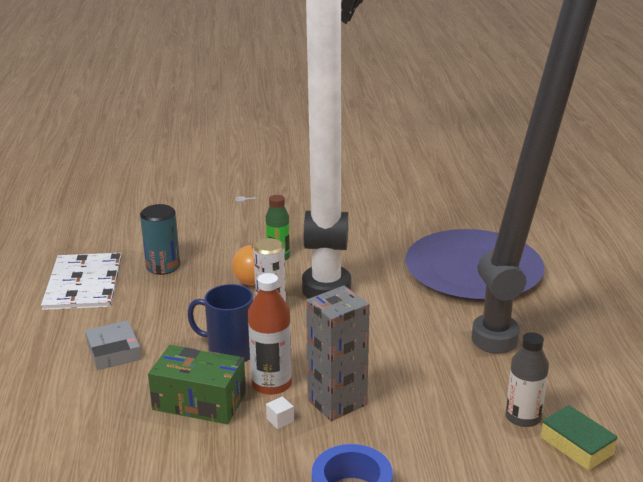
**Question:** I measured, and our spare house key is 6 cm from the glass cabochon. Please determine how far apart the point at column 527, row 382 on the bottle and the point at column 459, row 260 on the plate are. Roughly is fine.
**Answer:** 50 cm

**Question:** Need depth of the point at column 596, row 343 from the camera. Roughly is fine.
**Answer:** 159 cm

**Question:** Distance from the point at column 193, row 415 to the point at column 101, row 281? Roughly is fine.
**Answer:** 44 cm

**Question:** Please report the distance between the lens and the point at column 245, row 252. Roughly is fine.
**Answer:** 173 cm

